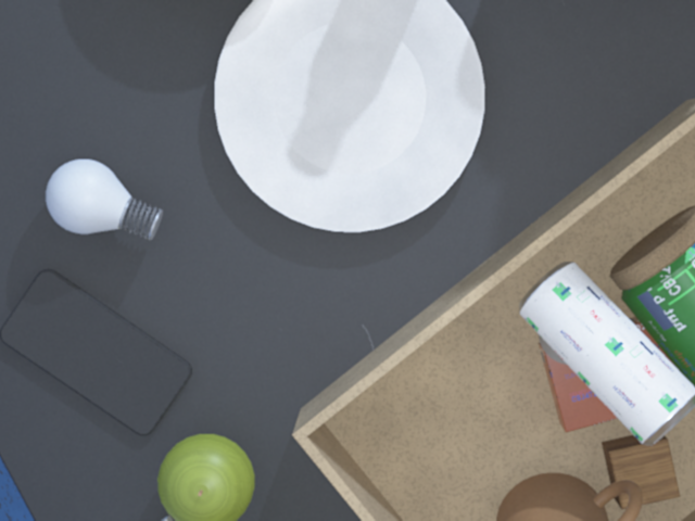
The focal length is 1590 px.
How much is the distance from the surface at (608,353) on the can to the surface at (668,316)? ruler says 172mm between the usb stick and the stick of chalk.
roughly 60mm

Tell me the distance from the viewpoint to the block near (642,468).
roughly 1186mm

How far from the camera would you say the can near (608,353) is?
roughly 1084mm

